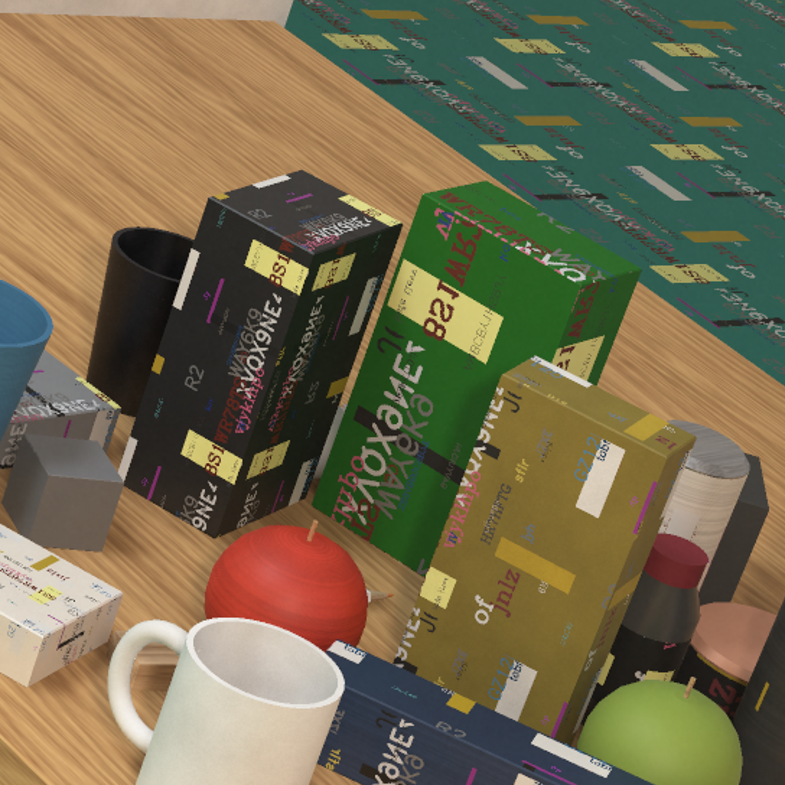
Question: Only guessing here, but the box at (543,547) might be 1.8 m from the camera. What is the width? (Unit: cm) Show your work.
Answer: Distance ≈ 167.2 cm
Edges: (451, 509), (636, 584)
Size in the image = √((636 - 451)² + (584 - 509)²) = 200 px
Focal length ≈ 3580 px
True size = distance · size in the image / focal length = 167.2 · 200 / 3580 = 9.3 cm
